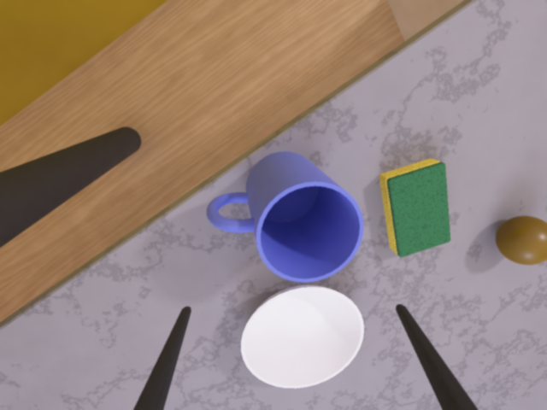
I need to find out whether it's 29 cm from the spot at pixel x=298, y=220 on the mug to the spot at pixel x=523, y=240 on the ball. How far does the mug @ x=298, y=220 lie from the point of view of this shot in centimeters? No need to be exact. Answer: 34 cm
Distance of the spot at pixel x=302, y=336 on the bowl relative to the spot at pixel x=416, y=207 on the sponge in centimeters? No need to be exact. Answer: 21 cm
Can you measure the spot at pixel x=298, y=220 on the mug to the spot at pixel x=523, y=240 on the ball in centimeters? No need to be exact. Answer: 25 cm
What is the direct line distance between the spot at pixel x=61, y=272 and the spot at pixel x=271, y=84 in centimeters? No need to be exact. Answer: 104 cm
